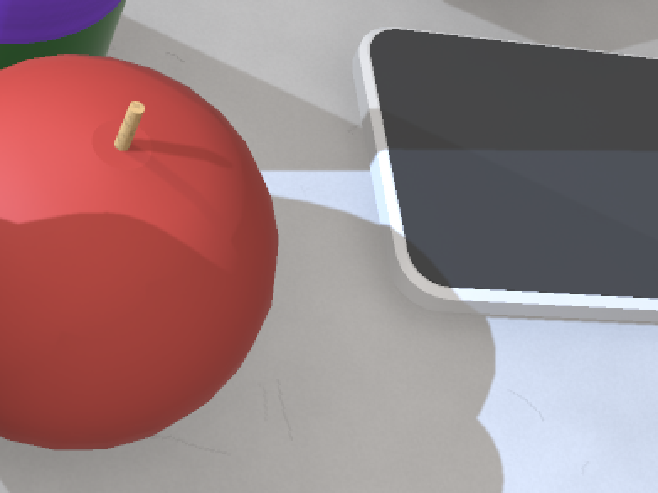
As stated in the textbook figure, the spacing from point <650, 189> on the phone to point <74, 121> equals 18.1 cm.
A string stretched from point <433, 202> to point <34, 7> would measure 11.5 cm.
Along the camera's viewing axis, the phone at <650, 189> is 45.2 cm out.
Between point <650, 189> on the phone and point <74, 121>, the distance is 18.1 cm.
